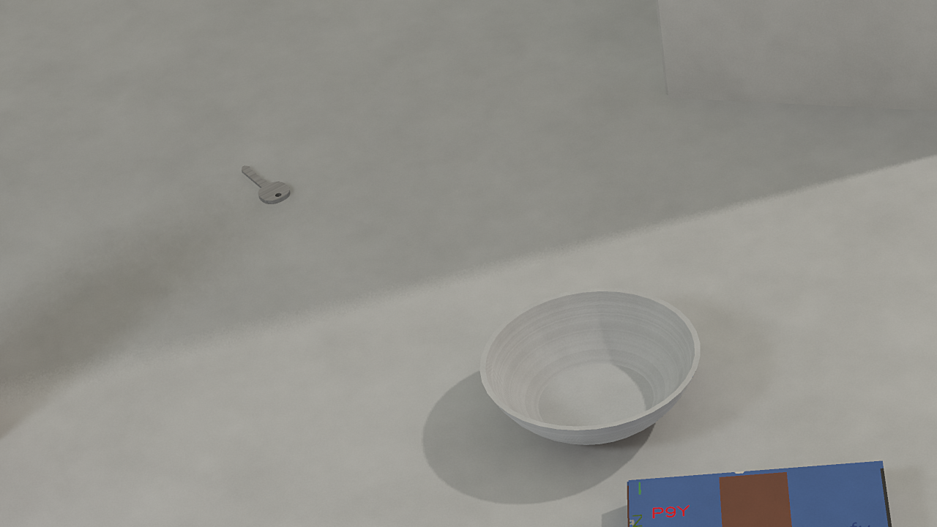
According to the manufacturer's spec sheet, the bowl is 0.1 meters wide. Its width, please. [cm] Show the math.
Physical span ≈ 10.0 cm, as given
Answer: 10.0 cm
